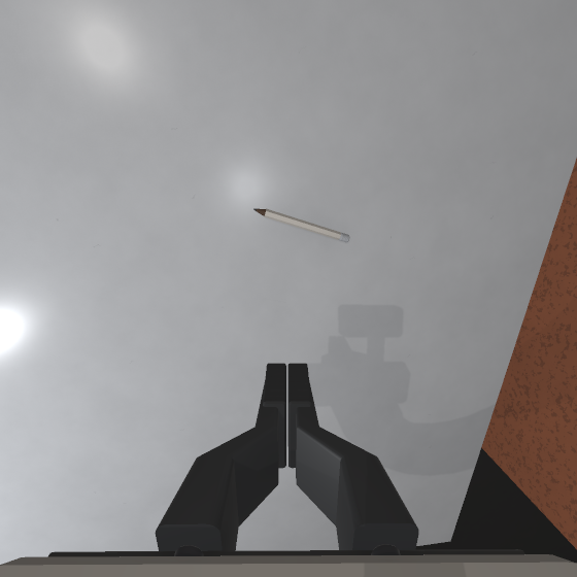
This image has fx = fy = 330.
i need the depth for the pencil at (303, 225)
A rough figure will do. 32 cm
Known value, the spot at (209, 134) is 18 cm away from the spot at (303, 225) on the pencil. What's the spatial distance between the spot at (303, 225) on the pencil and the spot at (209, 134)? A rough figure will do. 18 cm
